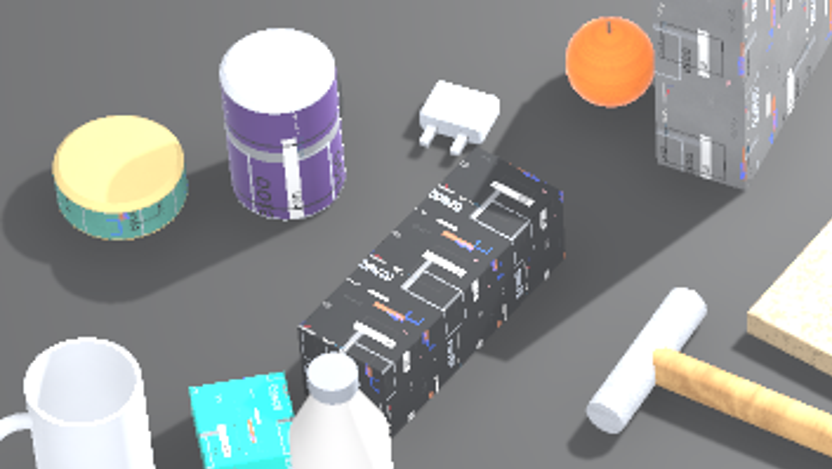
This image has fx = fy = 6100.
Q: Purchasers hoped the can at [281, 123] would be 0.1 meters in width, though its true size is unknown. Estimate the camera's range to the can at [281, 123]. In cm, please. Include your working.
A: True span ≈ 7.1 cm
Opposite edges: (227, 129), (337, 118)
Apparent span = √((337 − 227)² + (129 − 118)²) = 111 px
Depth = focal length × true span / apparent span = 6100 × 7.1 / 111 = 390.2 cm
